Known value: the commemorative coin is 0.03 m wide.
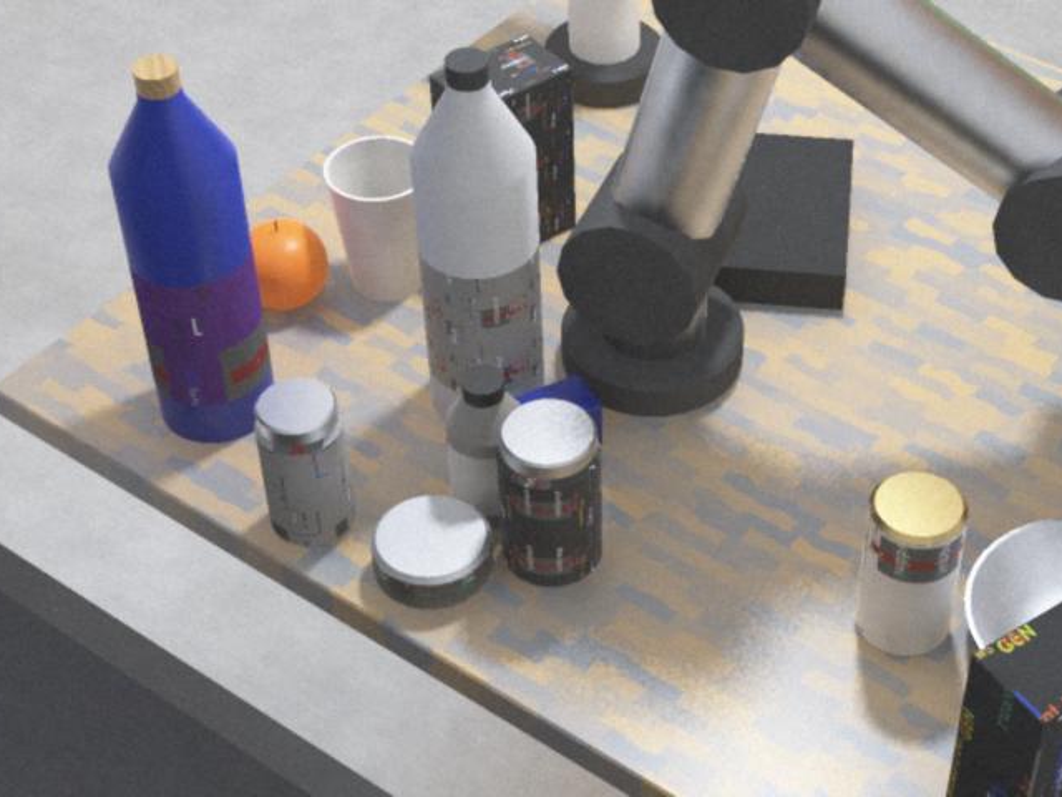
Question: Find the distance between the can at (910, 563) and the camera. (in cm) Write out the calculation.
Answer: True span ≈ 6.5 cm
Edge pixels: (861, 558), (958, 570)
Span in pixels = √((958 − 861)² + (570 − 558)²) = 98 px
Focal length ≈ 2060 px
Distance = focal length × true span ÷ span in pixels = 2060 × 6.5 ÷ 98 = 136.6 cm
